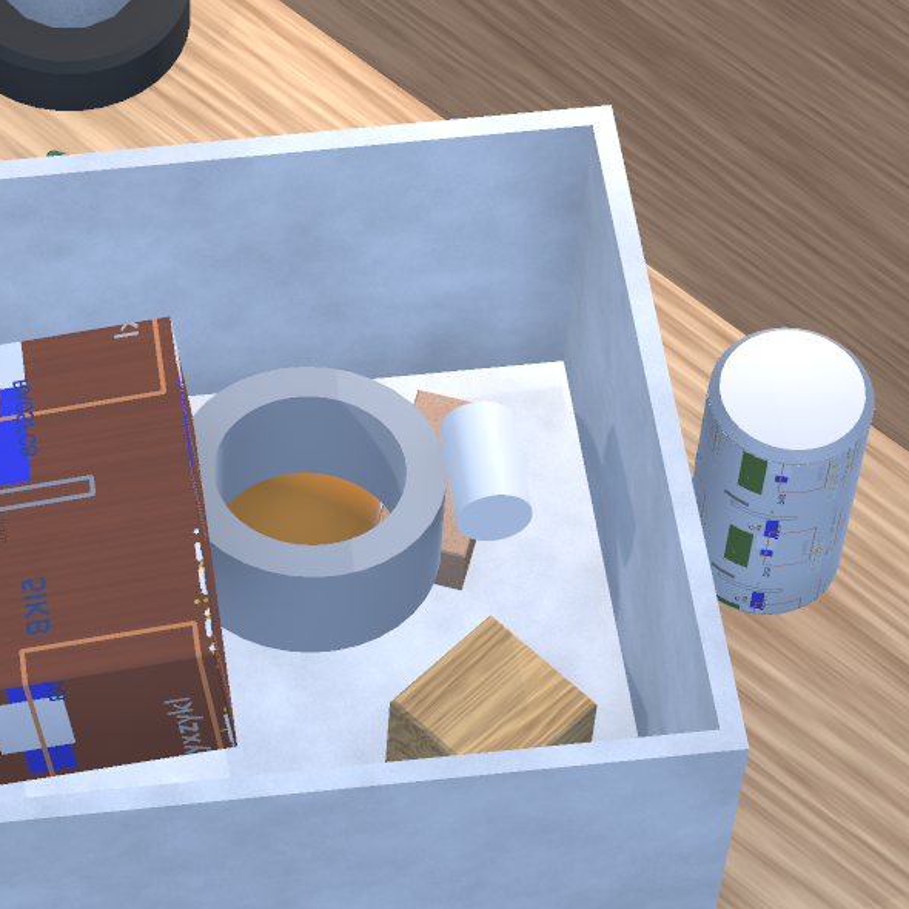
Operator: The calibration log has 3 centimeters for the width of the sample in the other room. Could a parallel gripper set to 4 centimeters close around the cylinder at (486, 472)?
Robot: Yes.
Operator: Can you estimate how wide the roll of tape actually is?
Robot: 9 centimeters.
